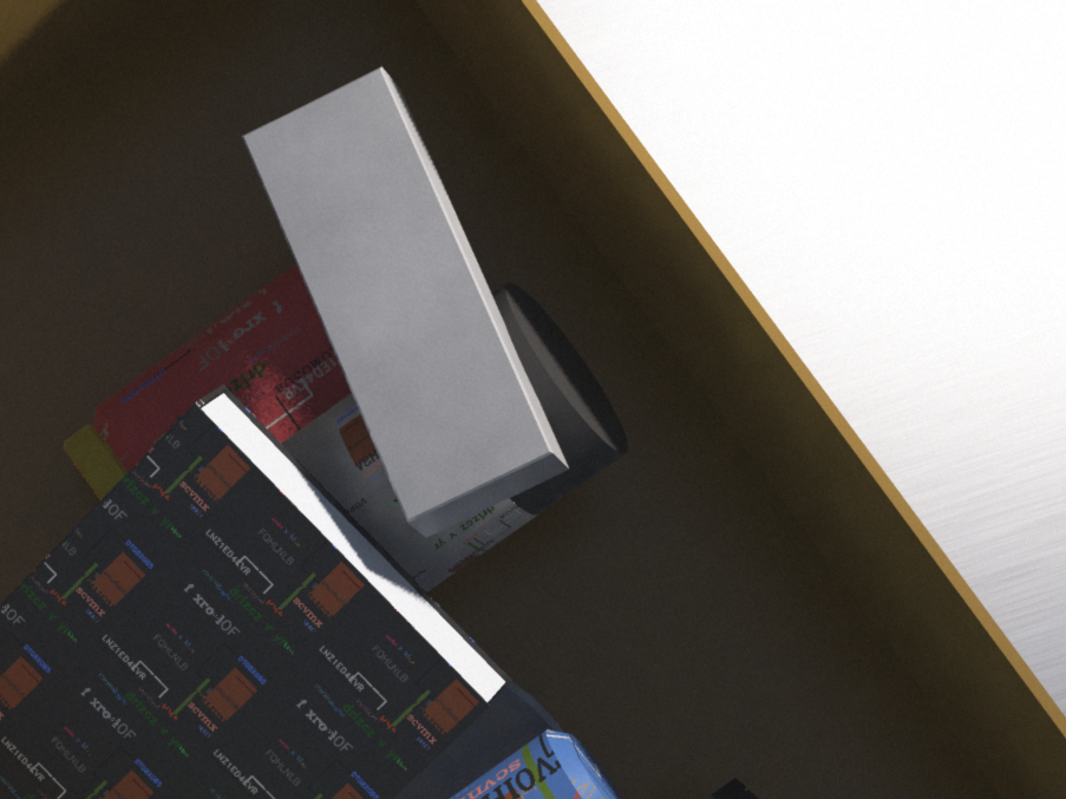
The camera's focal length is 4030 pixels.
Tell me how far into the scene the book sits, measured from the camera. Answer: roughly 144cm
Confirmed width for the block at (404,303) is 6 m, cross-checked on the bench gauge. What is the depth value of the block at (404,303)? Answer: roughly 143cm
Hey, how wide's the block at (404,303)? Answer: It looks closer to 6cm, so I'd double-check that 6 m.
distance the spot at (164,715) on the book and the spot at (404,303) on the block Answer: roughly 17cm
